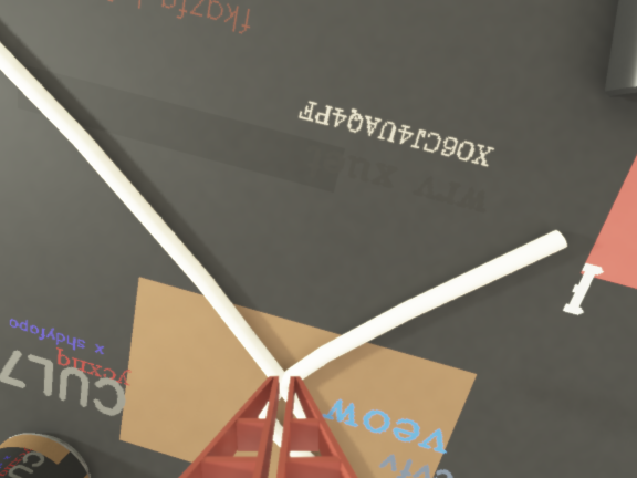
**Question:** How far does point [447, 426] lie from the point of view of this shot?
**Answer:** approximately 16.6 cm

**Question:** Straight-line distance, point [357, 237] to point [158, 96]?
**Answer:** approximately 9.1 cm

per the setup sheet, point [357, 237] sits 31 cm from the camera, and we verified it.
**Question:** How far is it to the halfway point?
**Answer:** 15.5 cm

